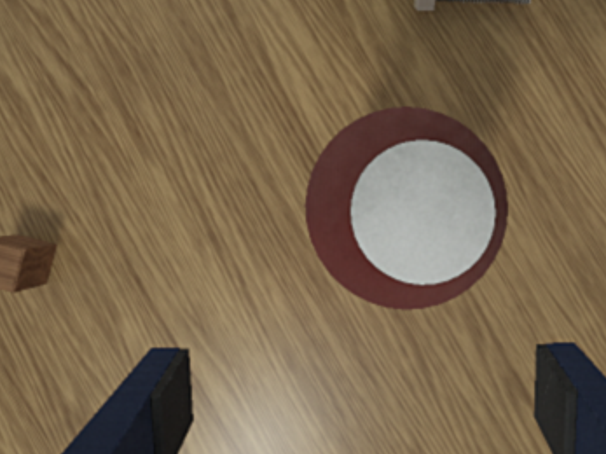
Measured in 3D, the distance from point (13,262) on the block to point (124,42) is 12.8cm.
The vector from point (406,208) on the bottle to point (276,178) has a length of 20.6cm.
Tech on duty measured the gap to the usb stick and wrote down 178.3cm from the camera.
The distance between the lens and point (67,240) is 34.1cm.
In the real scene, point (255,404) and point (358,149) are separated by 20.8cm, point to point.
